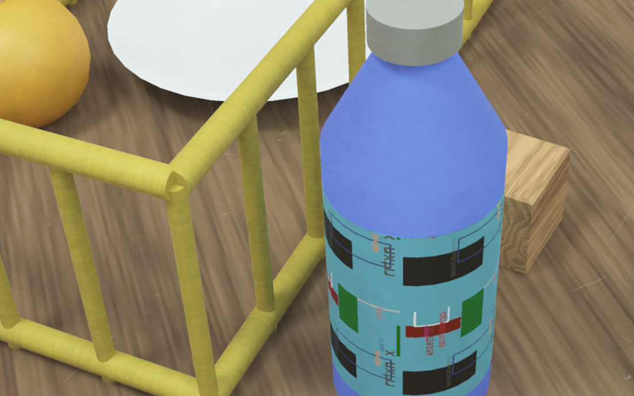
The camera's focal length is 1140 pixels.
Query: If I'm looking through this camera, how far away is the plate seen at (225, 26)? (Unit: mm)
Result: It's about 660 millimetres away.
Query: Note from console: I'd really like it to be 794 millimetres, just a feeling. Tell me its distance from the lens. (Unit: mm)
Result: About 660 millimetres.
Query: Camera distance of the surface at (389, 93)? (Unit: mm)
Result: 355 millimetres, roughly.
